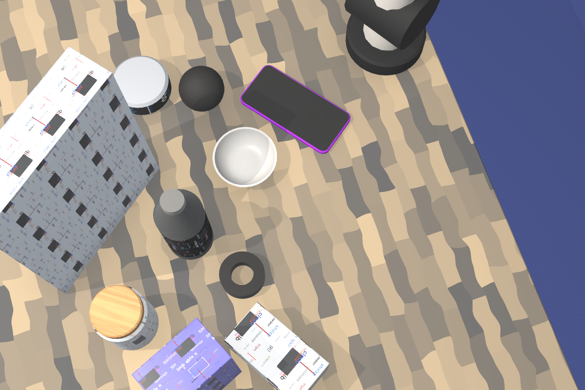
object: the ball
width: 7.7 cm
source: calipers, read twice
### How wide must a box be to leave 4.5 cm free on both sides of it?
16.7 cm

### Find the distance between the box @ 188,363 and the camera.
107.1 cm

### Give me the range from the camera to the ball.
132.9 cm

